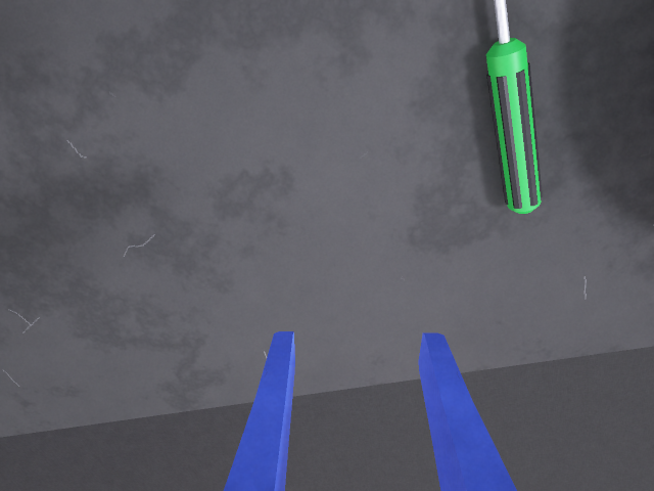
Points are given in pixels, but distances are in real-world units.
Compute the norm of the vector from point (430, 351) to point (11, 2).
191 mm
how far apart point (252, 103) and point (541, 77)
113 mm
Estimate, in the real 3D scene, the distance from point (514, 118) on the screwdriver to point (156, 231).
163 mm
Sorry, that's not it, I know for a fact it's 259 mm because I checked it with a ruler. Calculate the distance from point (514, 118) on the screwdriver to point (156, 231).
259 mm
